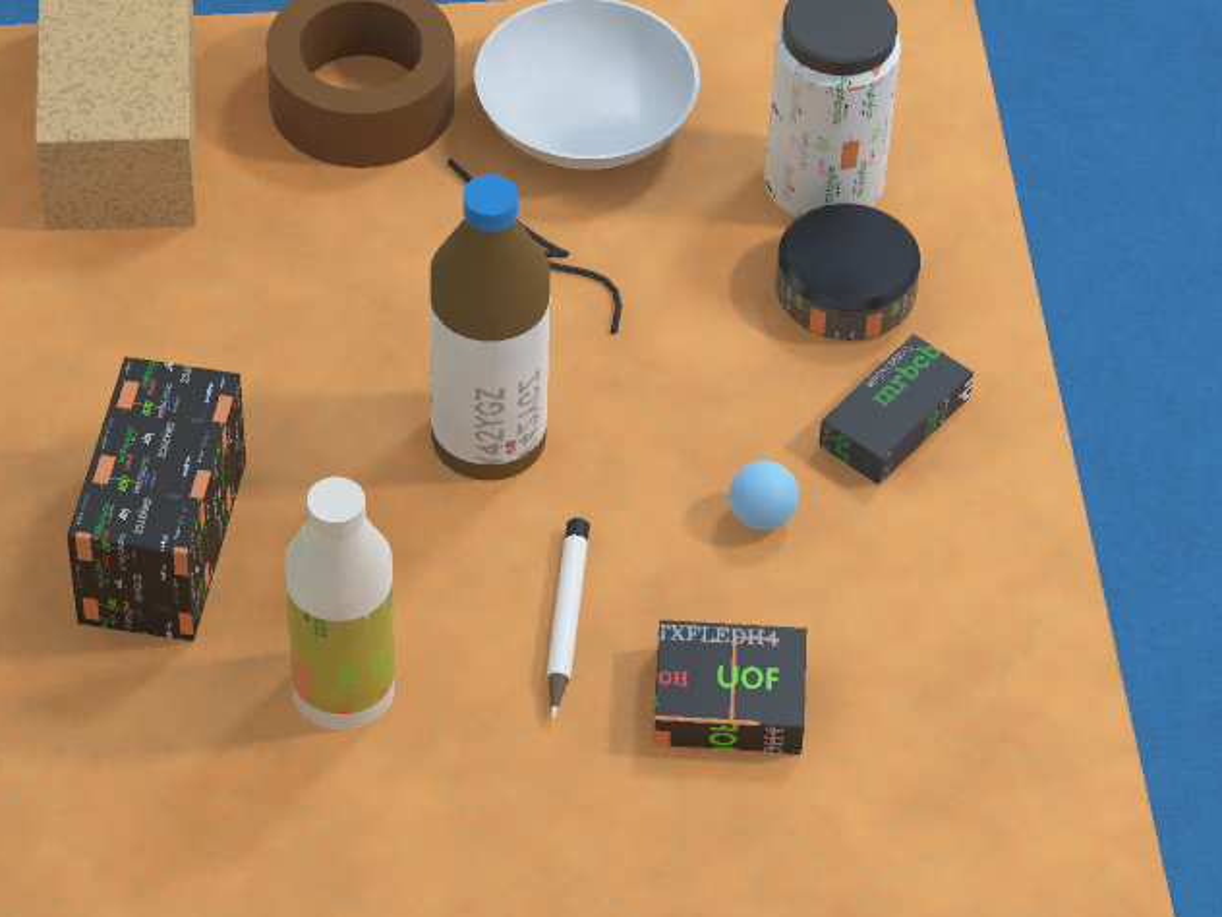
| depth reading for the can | 8 ft. |
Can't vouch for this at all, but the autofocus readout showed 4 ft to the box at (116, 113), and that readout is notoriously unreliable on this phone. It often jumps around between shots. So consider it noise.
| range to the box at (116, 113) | 8 ft. |
